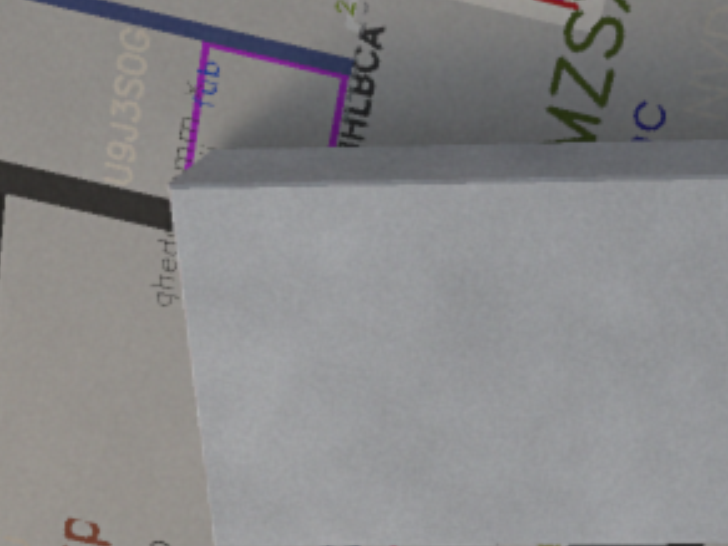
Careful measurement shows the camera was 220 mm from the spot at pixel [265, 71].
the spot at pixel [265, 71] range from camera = 220 mm.
